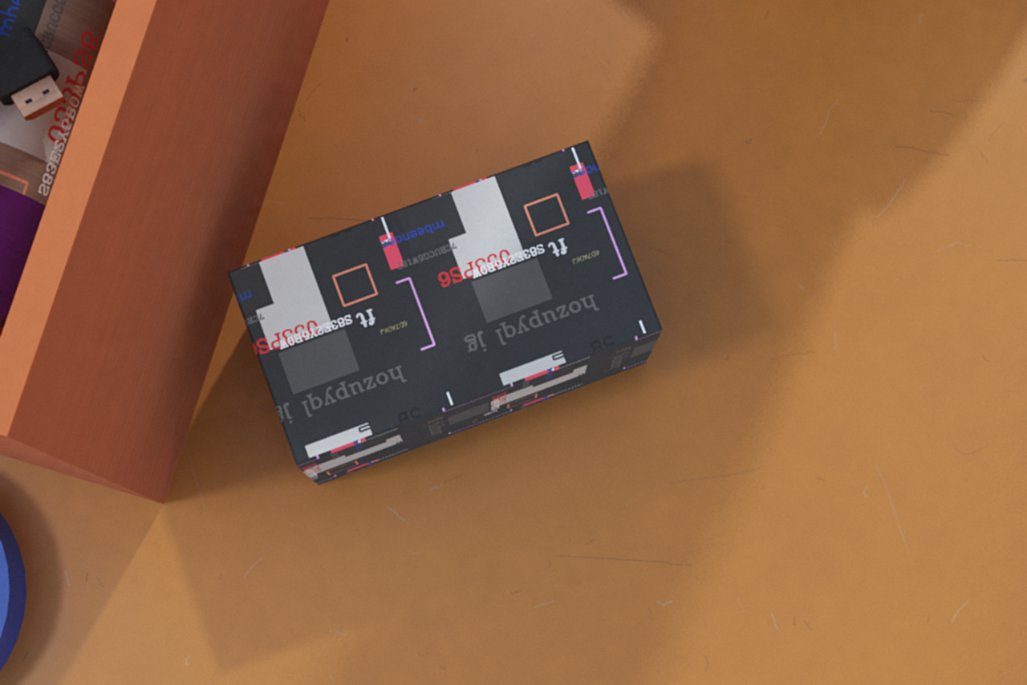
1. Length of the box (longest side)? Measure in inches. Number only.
4.7
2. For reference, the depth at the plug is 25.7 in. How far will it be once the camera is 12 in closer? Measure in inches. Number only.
13.7
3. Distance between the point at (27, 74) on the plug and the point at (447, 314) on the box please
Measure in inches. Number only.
6.3
